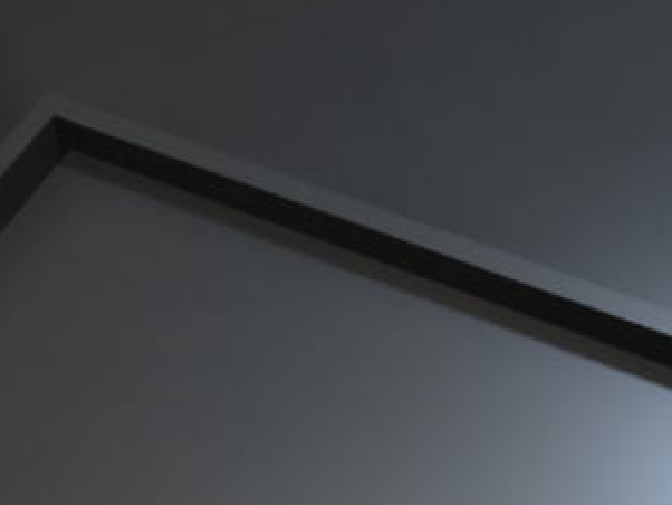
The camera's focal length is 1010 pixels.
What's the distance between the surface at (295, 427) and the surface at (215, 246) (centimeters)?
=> 6.5
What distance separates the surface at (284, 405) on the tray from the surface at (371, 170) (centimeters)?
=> 8.5
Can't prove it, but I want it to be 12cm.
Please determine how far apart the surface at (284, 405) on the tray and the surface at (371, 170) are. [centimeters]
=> 8.5
